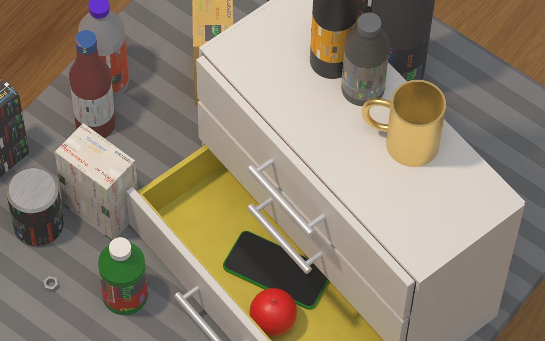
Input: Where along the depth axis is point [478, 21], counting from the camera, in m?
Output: 4.03 meters
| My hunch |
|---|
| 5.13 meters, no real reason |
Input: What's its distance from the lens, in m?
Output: 4.03 meters
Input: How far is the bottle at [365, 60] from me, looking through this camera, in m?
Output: 2.67 meters
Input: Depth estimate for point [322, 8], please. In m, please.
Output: 2.67 meters
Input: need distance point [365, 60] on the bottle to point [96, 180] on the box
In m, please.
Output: 0.46 meters
